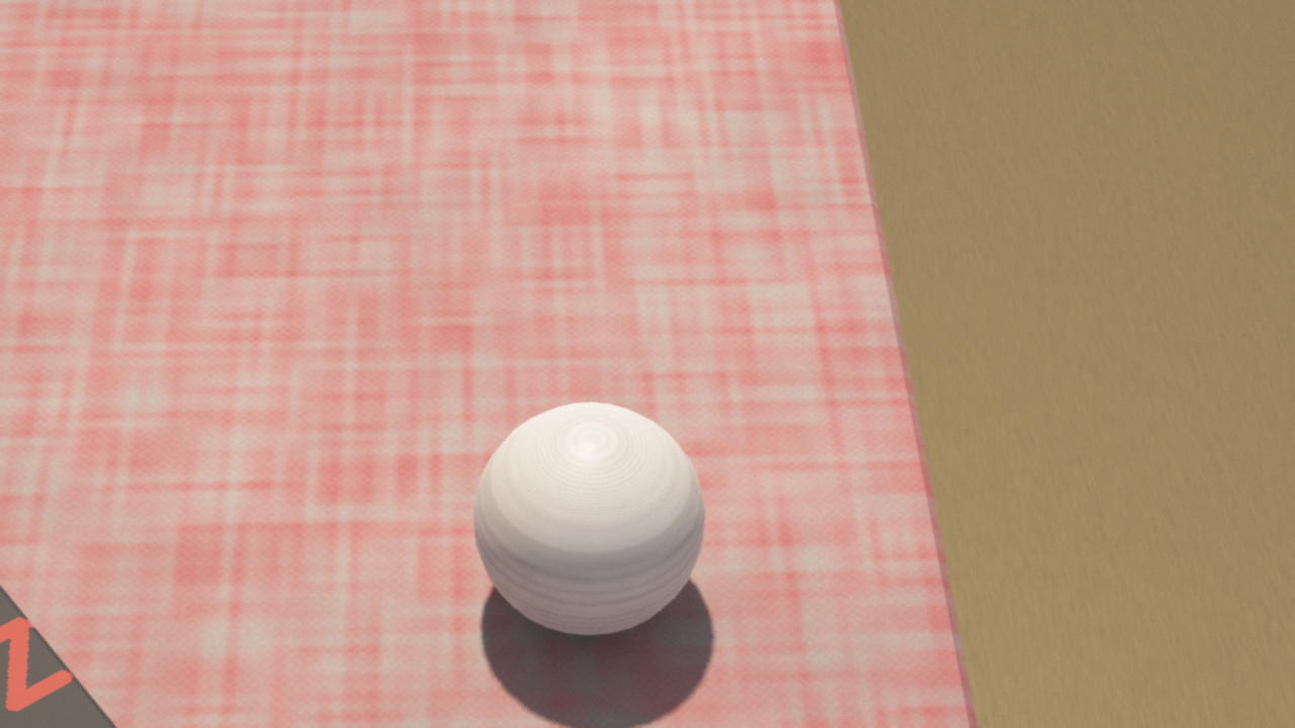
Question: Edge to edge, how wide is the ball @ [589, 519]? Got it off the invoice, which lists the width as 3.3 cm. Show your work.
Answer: Actual size ~ 3.3 cm (given)
There's nothing to calculate: the width is 3.3 cm.
